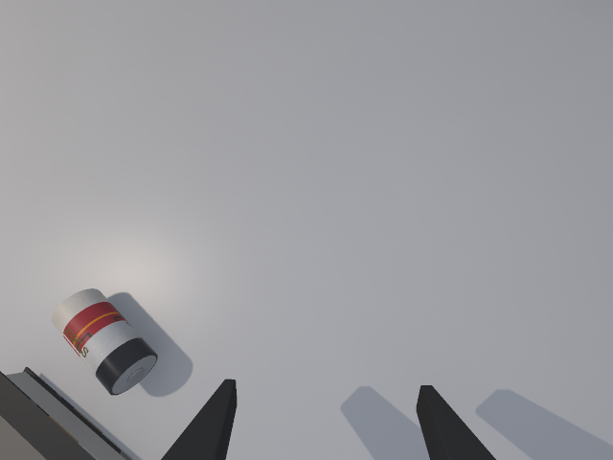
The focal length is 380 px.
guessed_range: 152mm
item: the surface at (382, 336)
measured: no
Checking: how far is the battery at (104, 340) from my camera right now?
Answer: The battery at (104, 340) has a depth from the camera of 179mm.
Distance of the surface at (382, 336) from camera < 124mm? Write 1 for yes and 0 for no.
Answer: 0
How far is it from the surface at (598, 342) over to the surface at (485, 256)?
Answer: Going straight from the surface at (598, 342) to the surface at (485, 256) covers 55mm.
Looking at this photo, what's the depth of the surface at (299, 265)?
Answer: The z-distance from the camera to the surface at (299, 265) is 191mm.
